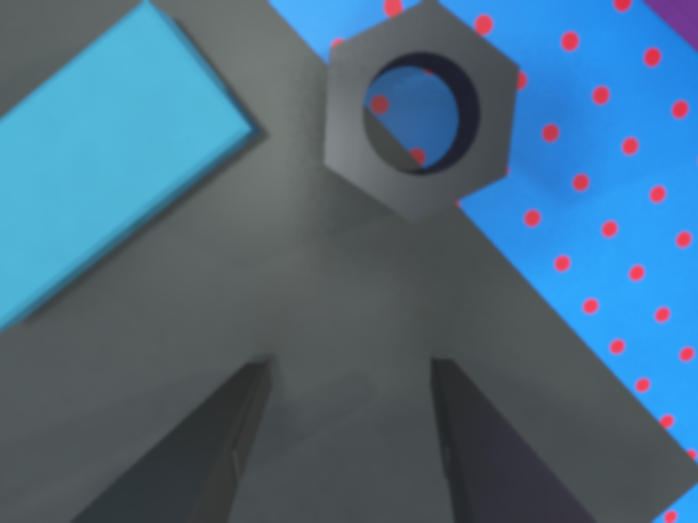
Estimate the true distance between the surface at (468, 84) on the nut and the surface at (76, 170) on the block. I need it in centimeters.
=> approx. 8.2 cm
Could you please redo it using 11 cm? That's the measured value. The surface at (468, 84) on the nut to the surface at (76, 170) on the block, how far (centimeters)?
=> 11 cm
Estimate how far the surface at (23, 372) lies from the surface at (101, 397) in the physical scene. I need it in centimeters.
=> approx. 2.6 cm
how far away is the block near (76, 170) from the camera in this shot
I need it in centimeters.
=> approx. 14.1 cm
